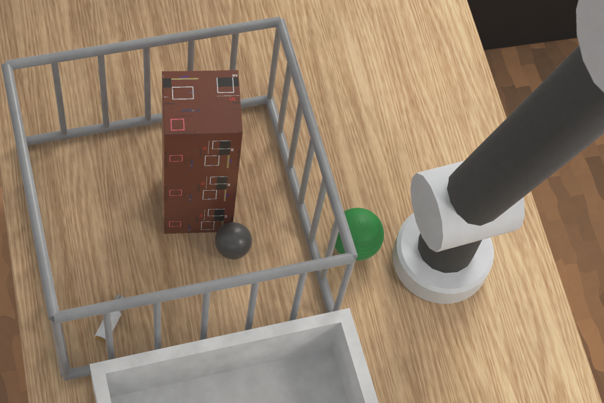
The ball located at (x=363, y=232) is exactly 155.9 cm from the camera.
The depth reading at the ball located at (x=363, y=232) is 155.9 cm.
